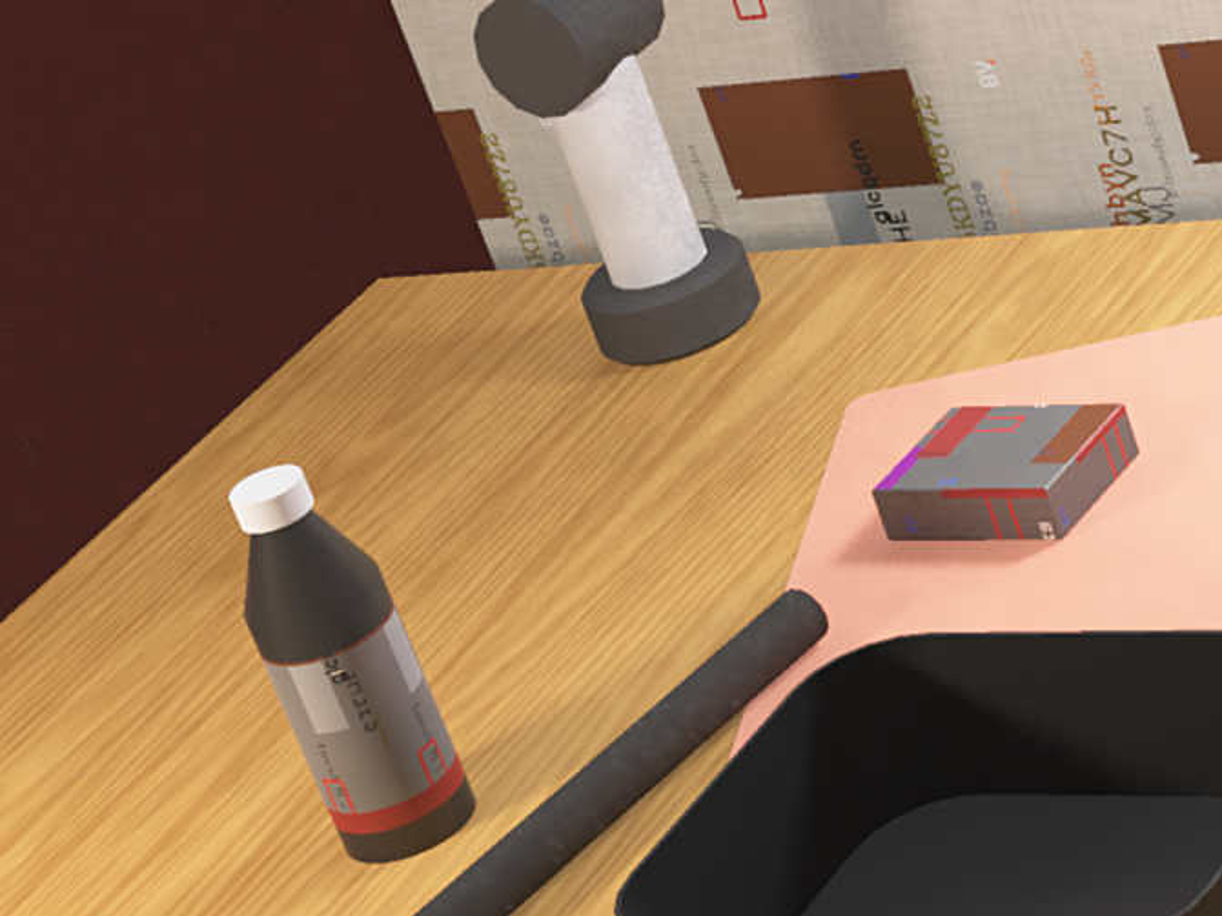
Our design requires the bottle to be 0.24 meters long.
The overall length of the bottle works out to 0.17 meters.
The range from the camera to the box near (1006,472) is 1.99 meters.
